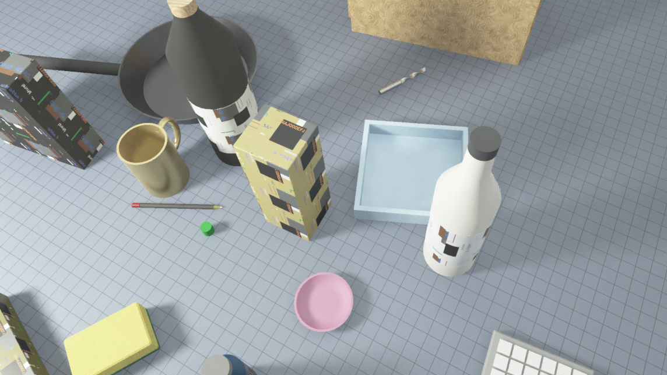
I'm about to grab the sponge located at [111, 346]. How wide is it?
Around 68 millimetres, I'd say.

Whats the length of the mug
119 millimetres.

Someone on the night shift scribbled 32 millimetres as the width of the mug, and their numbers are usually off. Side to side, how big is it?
72 millimetres or so.

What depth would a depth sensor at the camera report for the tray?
The tray sits about 816 millimetres away.

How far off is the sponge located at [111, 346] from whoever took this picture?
646 millimetres.

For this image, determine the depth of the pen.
Looks like 780 millimetres.

